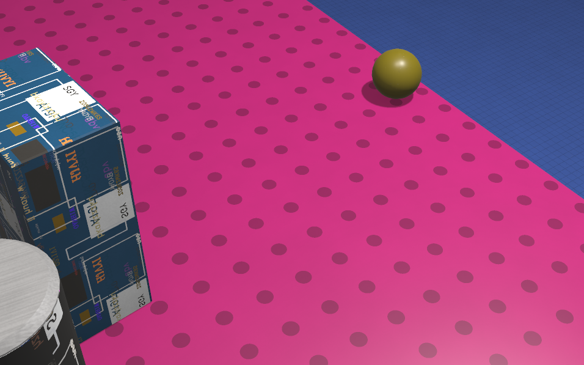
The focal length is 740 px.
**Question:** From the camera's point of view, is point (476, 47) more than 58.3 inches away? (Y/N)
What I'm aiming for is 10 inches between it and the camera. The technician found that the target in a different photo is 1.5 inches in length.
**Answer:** Y

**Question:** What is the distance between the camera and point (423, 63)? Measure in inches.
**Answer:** 71.4 inches

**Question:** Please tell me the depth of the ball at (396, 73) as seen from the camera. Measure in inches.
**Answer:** 23.9 inches

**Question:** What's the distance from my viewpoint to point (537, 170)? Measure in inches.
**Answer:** 22.4 inches

